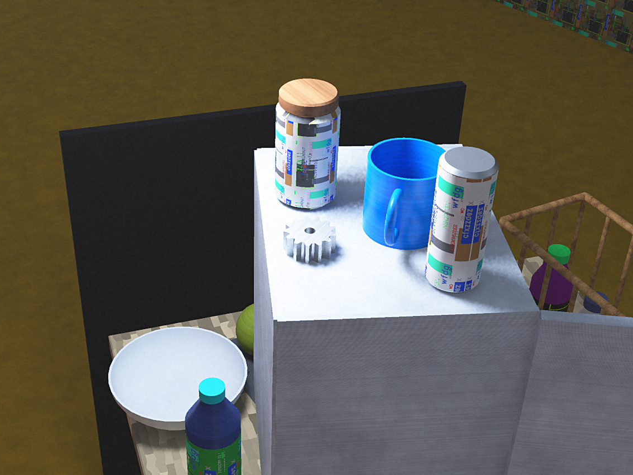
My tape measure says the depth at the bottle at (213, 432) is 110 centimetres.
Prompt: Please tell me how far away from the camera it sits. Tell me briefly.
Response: You said it's 110 centimetres.

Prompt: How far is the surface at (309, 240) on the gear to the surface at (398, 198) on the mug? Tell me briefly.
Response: 9.7 centimetres

